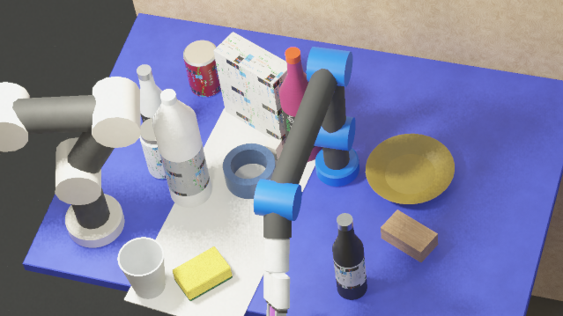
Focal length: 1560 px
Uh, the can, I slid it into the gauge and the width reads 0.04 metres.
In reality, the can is 0.04 metres wide.
